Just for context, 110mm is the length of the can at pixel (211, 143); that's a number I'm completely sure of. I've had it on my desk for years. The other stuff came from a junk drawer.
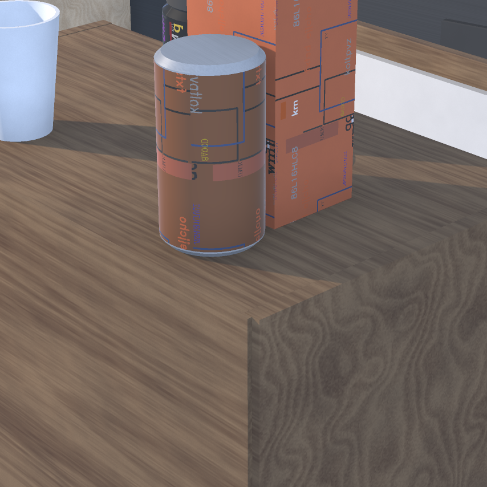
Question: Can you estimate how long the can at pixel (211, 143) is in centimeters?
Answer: 11

